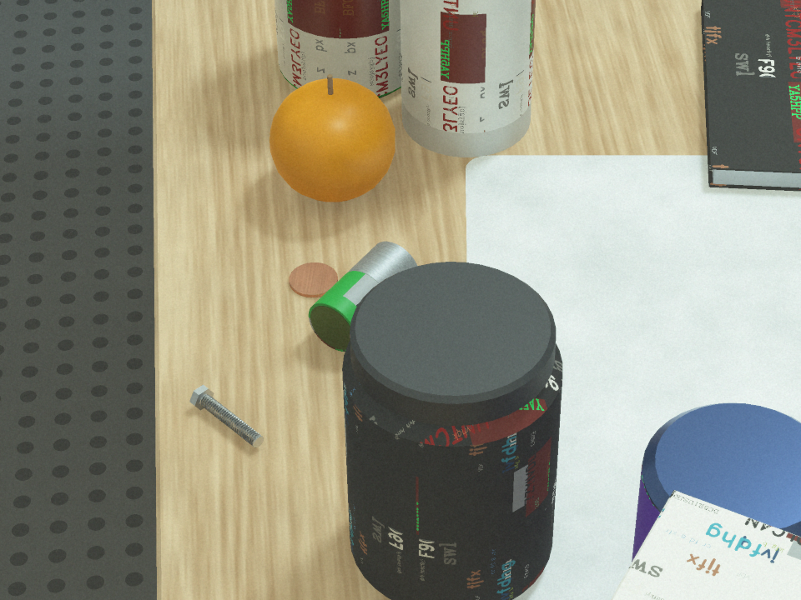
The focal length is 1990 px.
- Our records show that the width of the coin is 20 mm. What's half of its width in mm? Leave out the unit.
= 10
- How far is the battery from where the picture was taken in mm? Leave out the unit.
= 784
